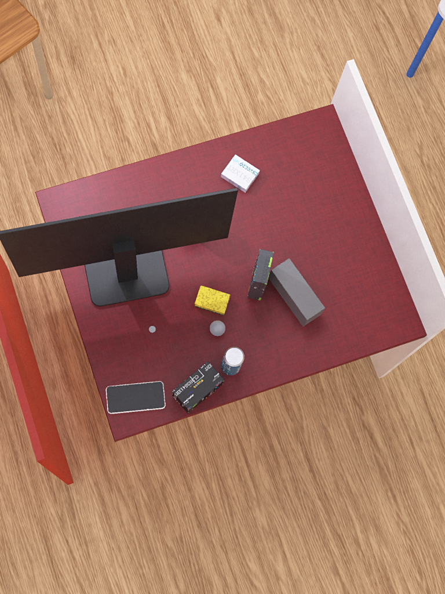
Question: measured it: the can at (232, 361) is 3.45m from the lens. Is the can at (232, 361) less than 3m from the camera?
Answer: no

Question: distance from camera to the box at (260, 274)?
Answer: 3.49m

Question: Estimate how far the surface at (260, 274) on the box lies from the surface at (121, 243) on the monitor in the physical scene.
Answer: 0.52m

